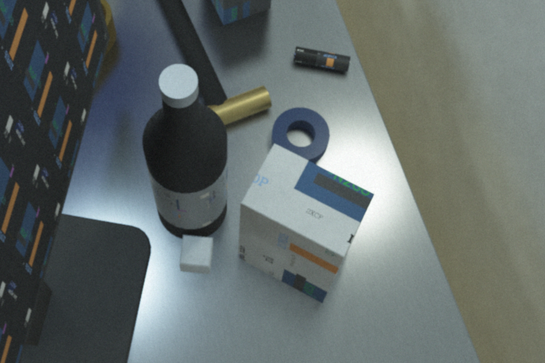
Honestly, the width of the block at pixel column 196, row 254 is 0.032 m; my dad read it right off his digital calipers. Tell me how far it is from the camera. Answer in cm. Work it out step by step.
Actual span = 3.2 cm, as given
Opposite edges: (180, 252), (212, 256)
Apparent span = √((212 - 180)² + (256 - 252)²) = 32 px
Focal length ≈ 840 px
Distance from the camera = focal length · actual span / apparent span = 840 · 3.2 / 32 = 84.0 cm
